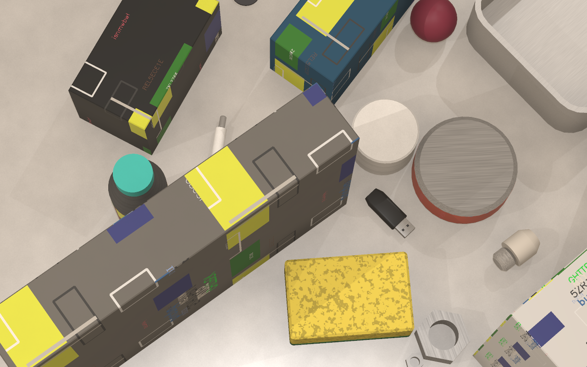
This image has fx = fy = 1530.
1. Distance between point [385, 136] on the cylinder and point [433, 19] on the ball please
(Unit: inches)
4.4 inches
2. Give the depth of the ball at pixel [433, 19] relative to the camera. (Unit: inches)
50.3 inches
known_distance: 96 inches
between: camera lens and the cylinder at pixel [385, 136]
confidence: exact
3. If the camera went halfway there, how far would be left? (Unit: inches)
48 inches
